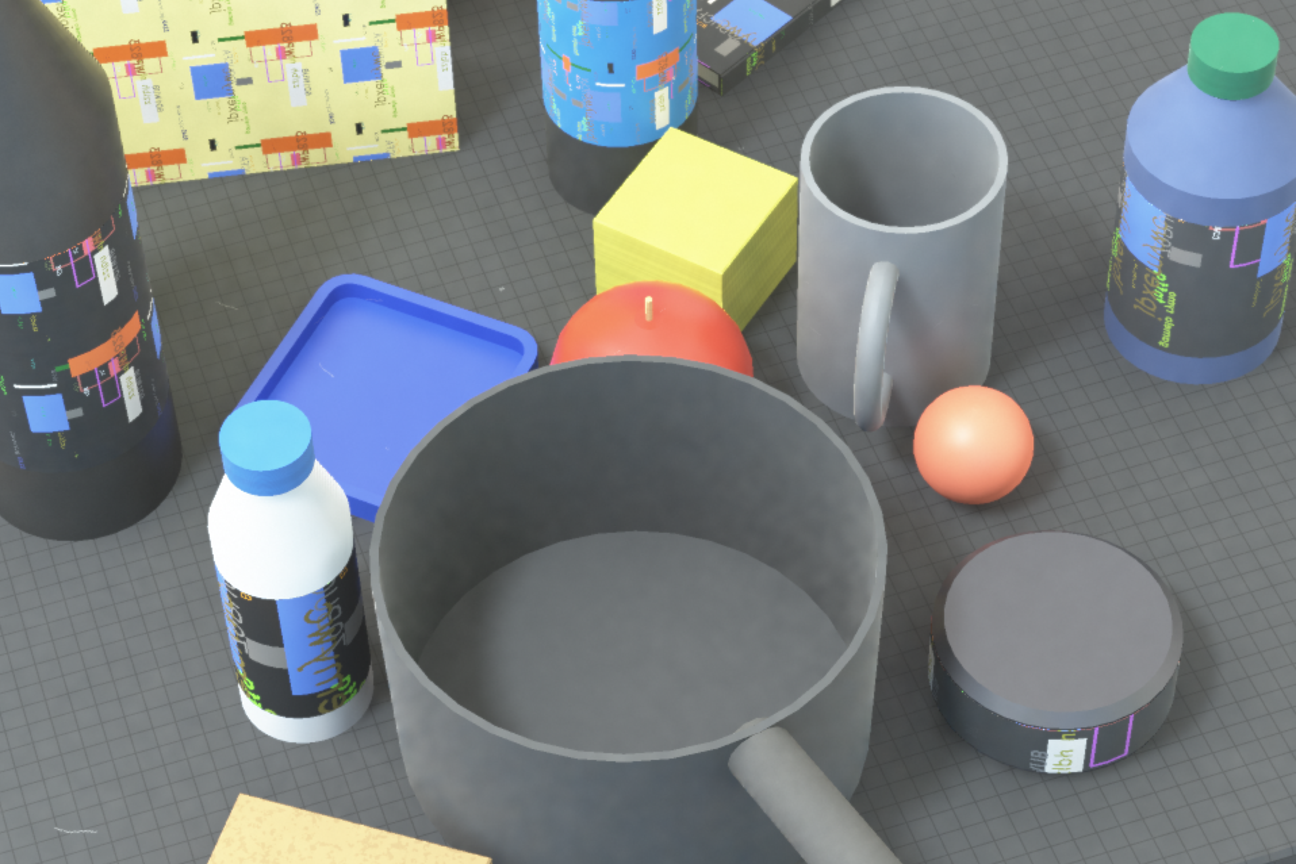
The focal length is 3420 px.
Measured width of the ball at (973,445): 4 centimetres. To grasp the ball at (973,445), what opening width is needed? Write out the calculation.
Physical size = 4.0 cm (given)
There's nothing to calculate: the width is 4.0 cm.
